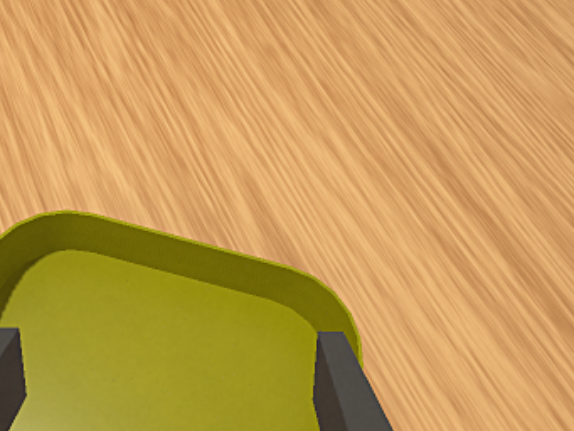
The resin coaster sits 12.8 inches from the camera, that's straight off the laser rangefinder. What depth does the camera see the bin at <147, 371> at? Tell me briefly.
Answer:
Somewhere near 15.2 inches.
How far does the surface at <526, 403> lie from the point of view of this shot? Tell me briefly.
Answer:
Roughly 18 inches.
